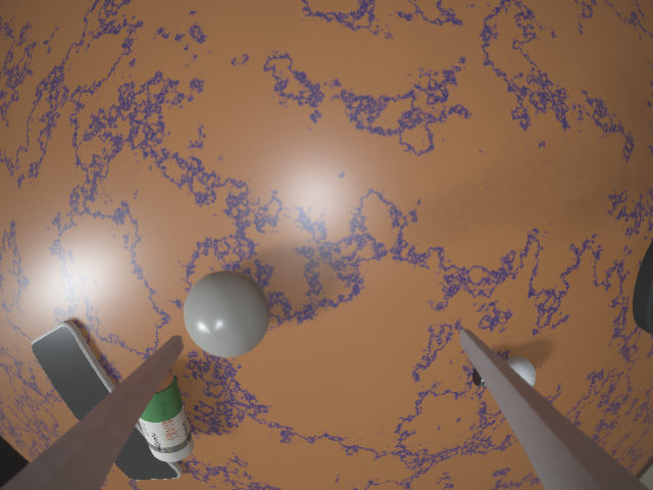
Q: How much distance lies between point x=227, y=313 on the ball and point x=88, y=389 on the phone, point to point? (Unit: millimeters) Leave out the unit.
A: 171
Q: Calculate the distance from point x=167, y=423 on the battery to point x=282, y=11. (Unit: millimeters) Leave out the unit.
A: 245
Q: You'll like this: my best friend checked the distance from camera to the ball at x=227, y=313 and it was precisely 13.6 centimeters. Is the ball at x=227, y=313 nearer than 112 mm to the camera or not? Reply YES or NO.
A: NO.
